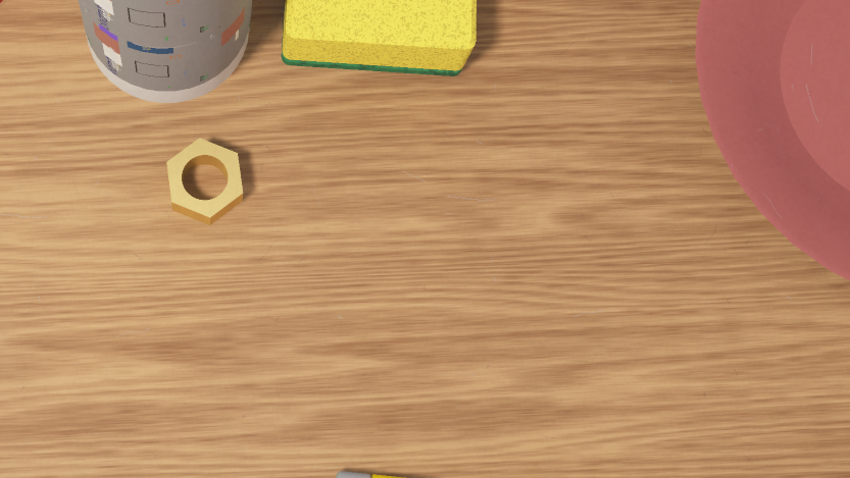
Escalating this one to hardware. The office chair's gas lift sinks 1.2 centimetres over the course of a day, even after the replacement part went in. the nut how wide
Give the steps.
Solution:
Distance: about 54.5 cm
Edges: (170, 185), (240, 177)
Span in the image = sqrt((240 - 170)^2 + (185 - 177)^2) = 70 px
Focal length: about 1530 px
Real span = distance * span in the image / focal length = 54.5 * 70 / 1530 = 2.5 cm
